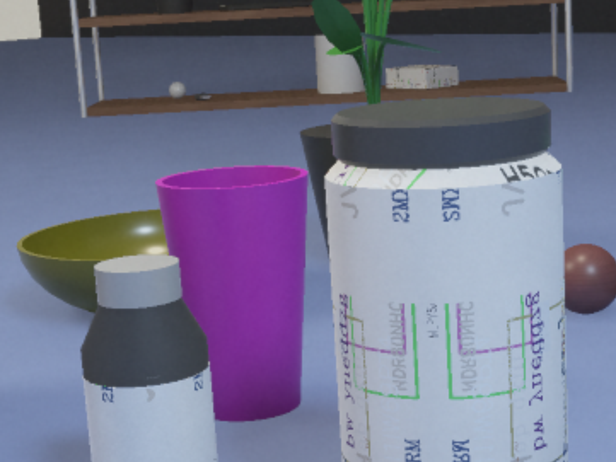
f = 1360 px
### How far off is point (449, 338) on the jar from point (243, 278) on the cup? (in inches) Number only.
7.8

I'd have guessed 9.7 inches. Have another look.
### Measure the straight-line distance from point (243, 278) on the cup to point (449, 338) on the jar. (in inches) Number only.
7.8

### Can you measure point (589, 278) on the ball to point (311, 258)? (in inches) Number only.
10.6

